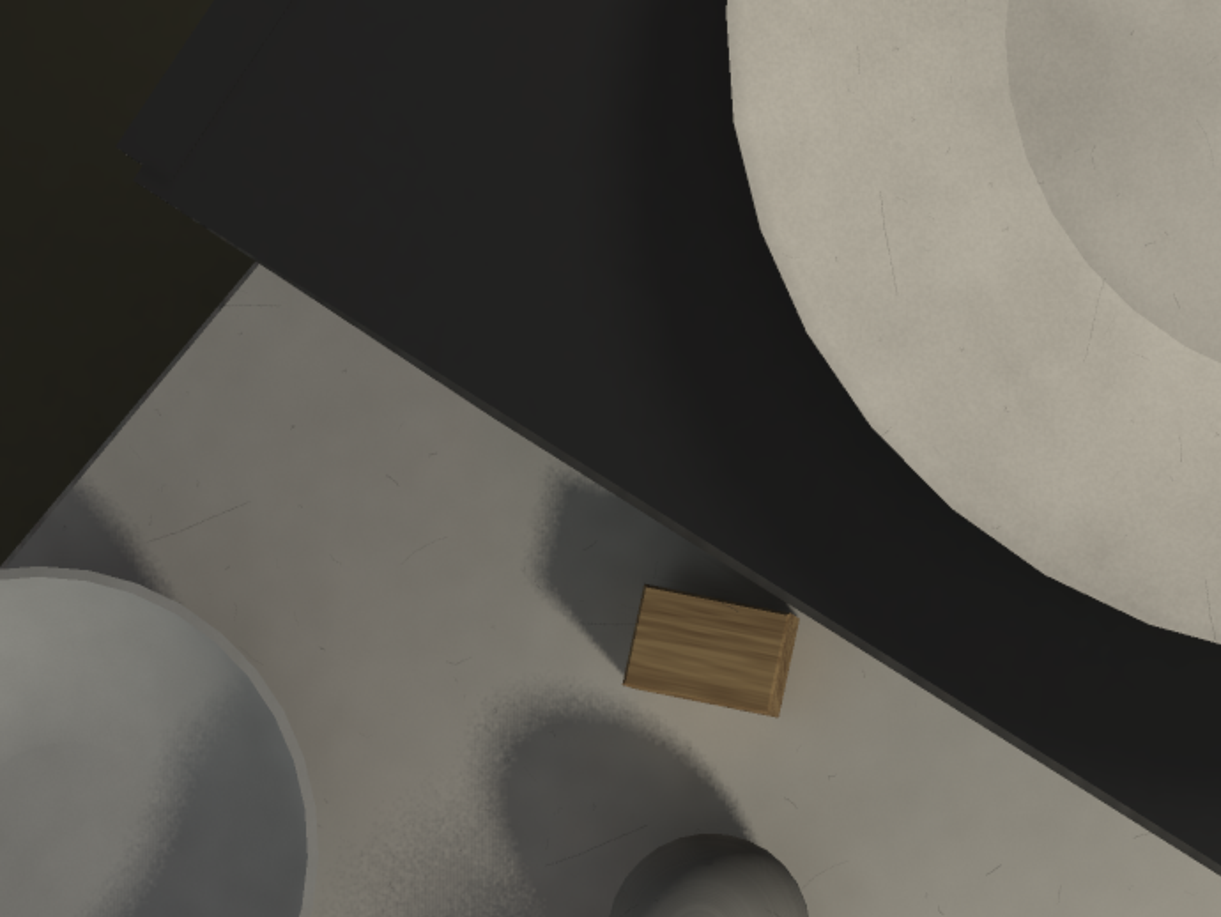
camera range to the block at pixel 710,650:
108.7 cm
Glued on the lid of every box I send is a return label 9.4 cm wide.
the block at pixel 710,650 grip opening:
2.9 cm
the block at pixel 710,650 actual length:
4.5 cm
